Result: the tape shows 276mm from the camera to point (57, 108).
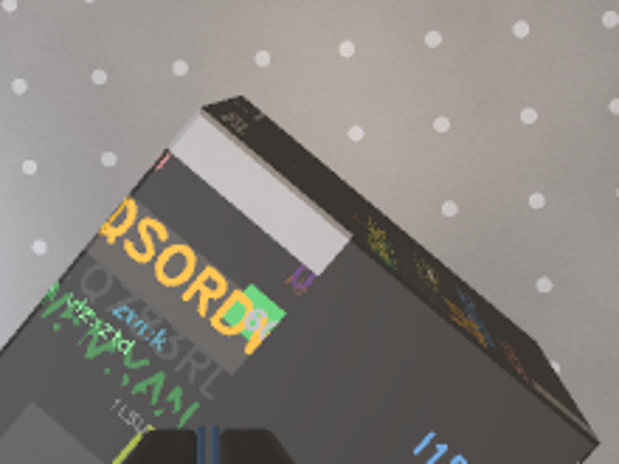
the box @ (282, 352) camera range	205mm
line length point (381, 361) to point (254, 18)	103mm
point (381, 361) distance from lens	205mm
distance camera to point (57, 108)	276mm
